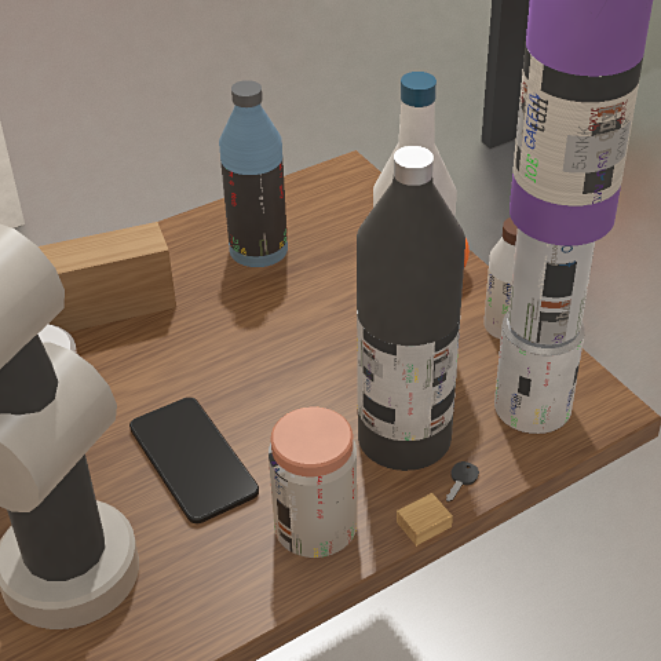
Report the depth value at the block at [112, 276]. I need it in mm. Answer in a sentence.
The block at [112, 276] is at a depth of 1194 mm.

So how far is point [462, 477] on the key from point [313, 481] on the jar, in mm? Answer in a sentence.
Taking depth into account, point [462, 477] on the key and point [313, 481] on the jar are 183 mm apart.

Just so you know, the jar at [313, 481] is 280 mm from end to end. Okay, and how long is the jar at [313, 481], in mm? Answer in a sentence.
The longest visible dimension of the jar at [313, 481] is 280 mm.

